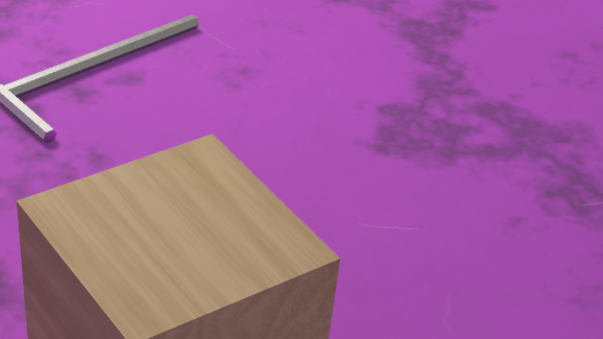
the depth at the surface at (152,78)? 37.9 cm
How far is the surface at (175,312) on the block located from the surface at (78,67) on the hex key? 16 cm
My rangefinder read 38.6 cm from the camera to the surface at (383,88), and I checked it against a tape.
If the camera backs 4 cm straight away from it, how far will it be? 42.6 cm
